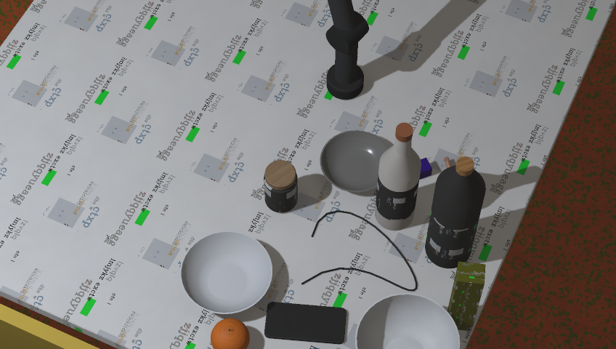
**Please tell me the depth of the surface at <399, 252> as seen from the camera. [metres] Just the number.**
2.45

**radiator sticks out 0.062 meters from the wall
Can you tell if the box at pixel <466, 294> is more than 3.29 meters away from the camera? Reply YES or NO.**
NO

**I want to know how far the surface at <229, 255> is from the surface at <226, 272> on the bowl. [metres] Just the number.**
0.03

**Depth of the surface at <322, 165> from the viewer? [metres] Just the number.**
2.52

